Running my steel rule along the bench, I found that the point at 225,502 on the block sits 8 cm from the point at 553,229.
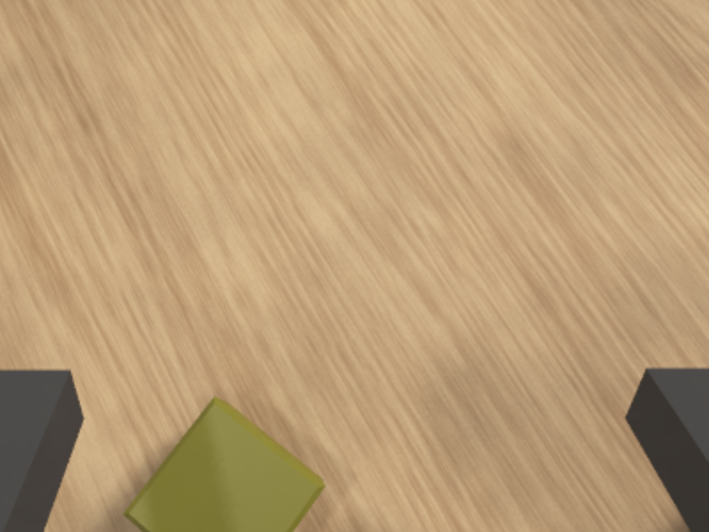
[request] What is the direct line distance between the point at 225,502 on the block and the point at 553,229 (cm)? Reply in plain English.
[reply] The answer is 8 cm.
